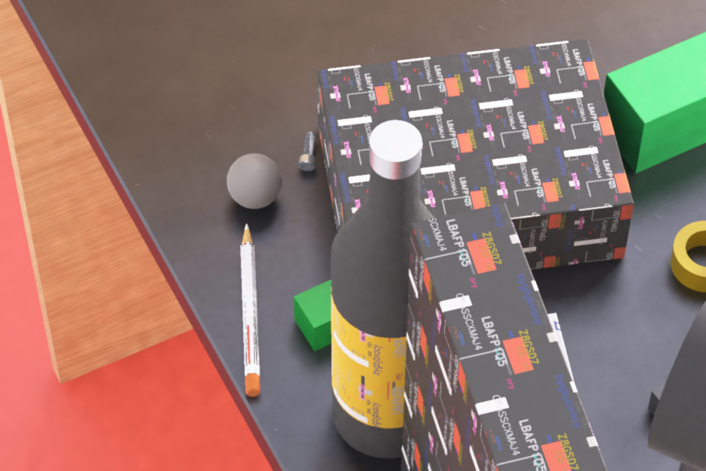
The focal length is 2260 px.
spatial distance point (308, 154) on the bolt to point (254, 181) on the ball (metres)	0.06
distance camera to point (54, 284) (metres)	2.19
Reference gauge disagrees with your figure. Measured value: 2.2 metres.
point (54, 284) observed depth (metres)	2.2
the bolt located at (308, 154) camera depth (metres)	1.67
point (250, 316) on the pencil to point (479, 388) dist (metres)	0.39
